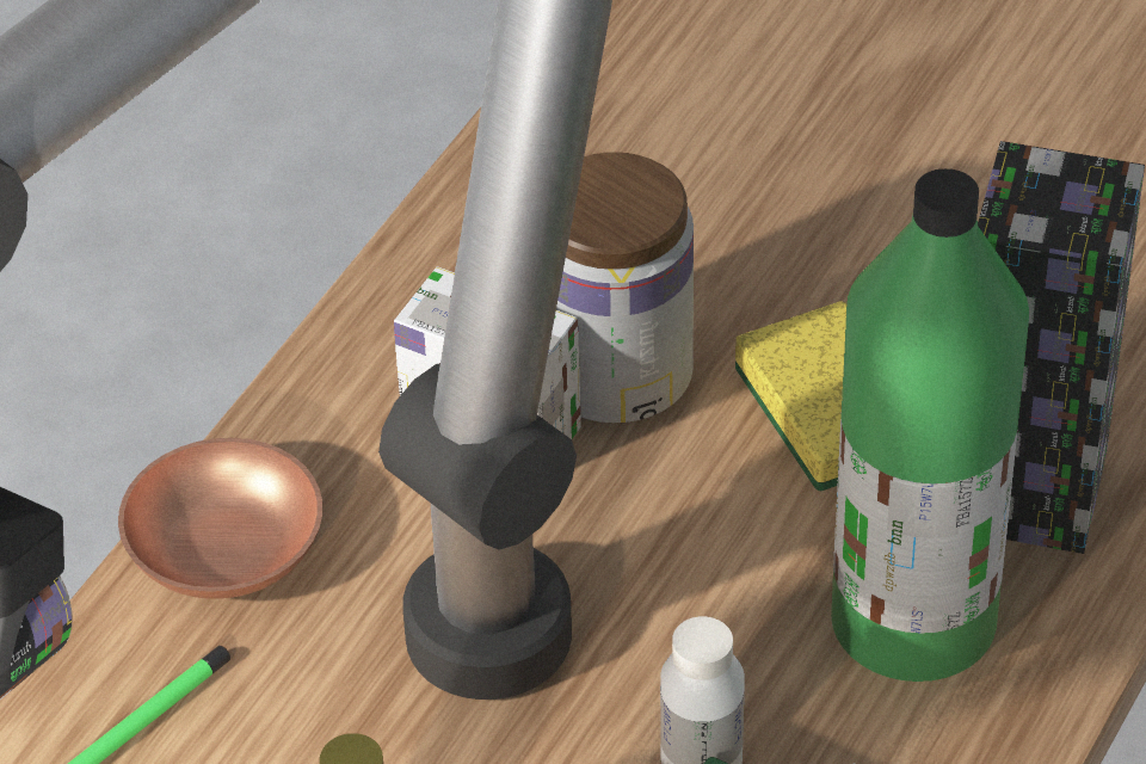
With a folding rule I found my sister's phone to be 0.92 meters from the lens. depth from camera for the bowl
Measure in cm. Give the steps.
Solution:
Real span ≈ 10.8 cm
Endpoints: (118, 518), (320, 518)
Span in the image = 320 - 118 = 202 px
Focal length ≈ 3460 px
Depth = focal length · real span / span in the image = 3460 · 10.8 / 202 = 185.0 cm
